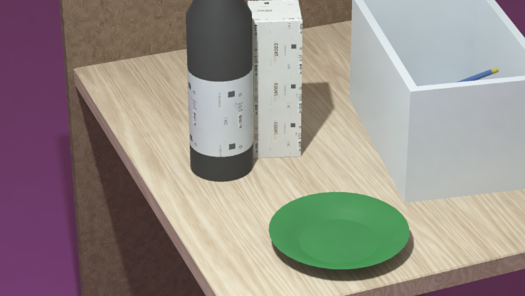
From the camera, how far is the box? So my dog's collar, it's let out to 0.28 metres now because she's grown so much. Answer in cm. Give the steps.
Actual span ≈ 6.6 cm
Edges: (253, 79), (301, 77)
Apparent span = √((301 − 253)² + (79 − 77)²) = 48 px
Focal length ≈ 1540 px
Distance from the camera = focal length × actual span / apparent span = 1540 × 6.6 / 48 = 211.8 cm
